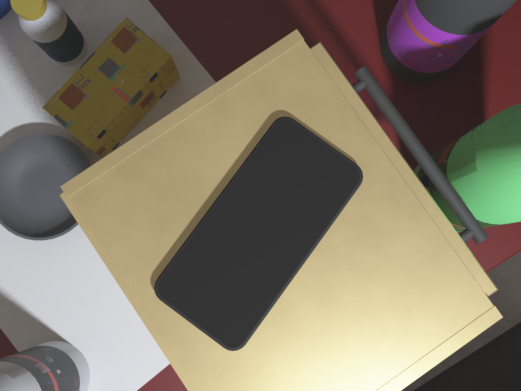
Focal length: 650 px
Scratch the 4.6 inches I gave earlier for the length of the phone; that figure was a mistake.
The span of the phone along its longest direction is 5.7 inches.
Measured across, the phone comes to 2.8 inches.
